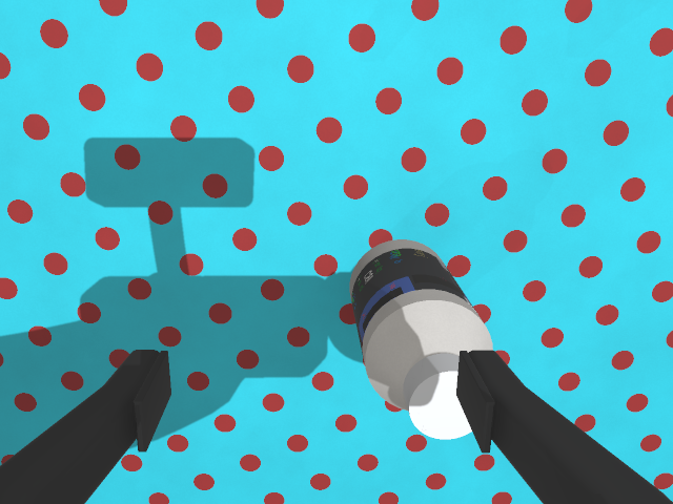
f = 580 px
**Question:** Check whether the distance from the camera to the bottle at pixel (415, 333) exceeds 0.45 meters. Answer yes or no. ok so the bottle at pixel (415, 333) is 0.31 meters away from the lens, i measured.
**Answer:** No.

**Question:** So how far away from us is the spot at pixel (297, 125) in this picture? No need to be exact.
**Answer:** Approx. 0.39 meters.

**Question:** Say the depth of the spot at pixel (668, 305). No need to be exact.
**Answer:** Approx. 0.45 meters.

